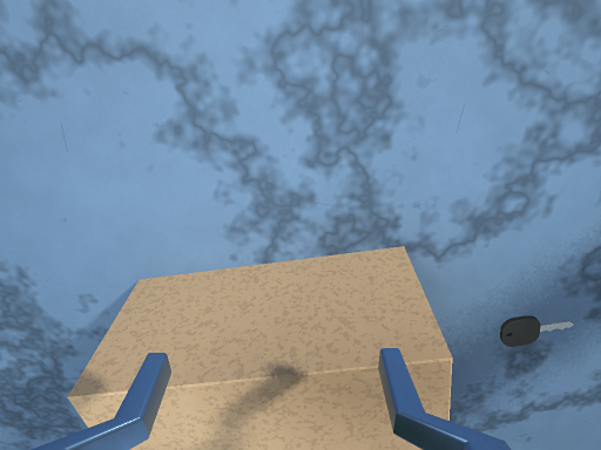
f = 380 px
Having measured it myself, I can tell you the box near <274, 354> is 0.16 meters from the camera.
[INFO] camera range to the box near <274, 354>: 0.16 meters
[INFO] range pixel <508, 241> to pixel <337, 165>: 0.107 meters
